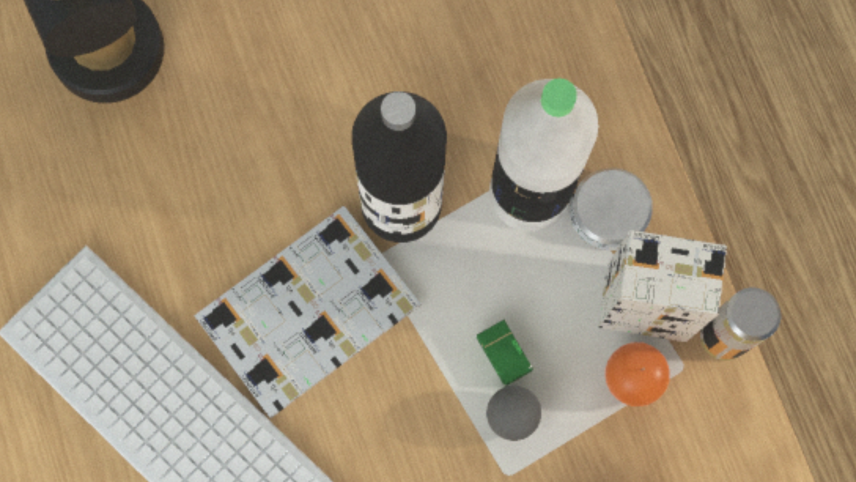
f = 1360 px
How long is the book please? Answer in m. That's around 0.2 m.
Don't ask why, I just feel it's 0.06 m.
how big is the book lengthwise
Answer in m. I'd put the book at 0.2 m.
